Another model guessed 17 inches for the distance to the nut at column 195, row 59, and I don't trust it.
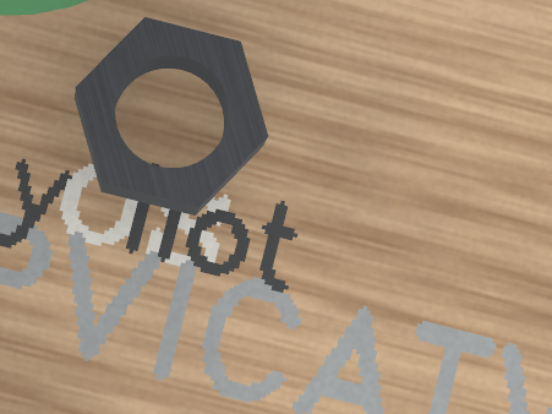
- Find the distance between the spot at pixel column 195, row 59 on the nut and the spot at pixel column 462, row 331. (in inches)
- 1.7 inches
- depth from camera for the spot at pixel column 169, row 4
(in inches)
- 15.2 inches
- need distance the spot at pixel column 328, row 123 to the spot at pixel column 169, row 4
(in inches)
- 0.9 inches
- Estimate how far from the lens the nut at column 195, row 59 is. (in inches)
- 14.8 inches
